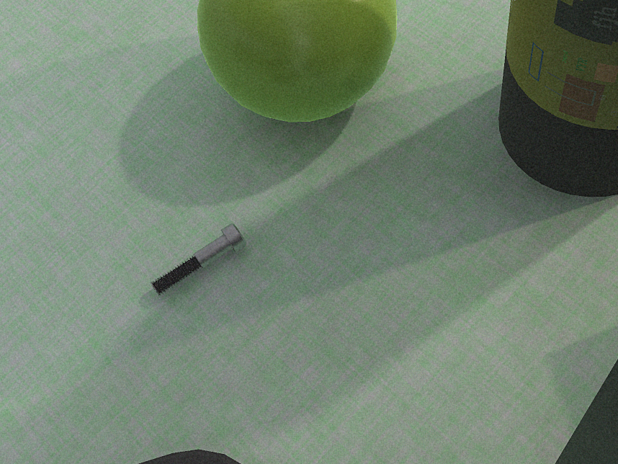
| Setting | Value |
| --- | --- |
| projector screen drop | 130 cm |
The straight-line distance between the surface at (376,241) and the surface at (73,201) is 11.3 cm.
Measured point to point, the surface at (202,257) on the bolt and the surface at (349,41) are 8.5 cm apart.
